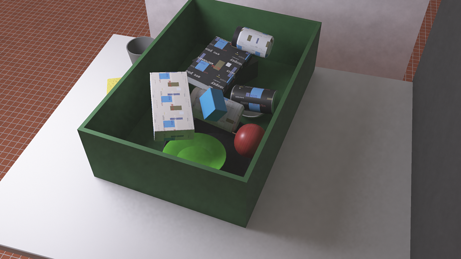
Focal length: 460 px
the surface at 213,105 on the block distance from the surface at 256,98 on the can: 17.1 cm.
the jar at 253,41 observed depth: 125.9 cm.
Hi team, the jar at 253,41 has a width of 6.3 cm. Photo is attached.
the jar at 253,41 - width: 6.3 cm.
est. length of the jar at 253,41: 11.1 cm.
